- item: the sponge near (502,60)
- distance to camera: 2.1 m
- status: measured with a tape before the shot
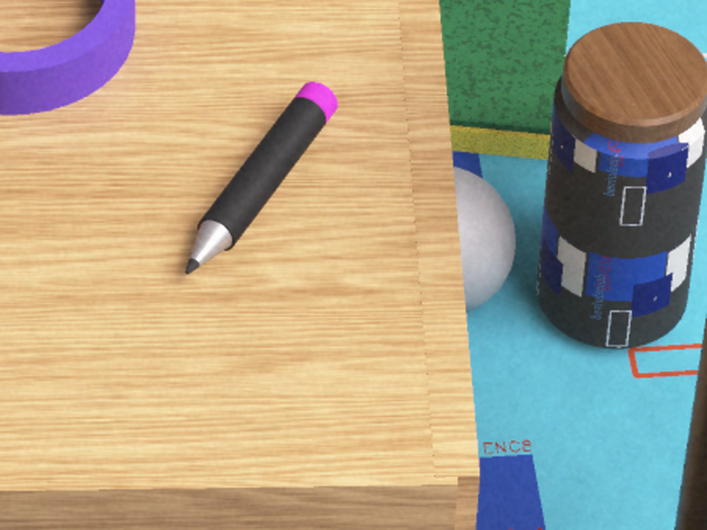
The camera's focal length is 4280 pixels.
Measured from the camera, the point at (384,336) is 1.6 m away.
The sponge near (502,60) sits 2.1 m from the camera.
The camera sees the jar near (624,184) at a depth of 1.92 m.
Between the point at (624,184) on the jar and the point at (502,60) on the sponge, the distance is 0.2 m.
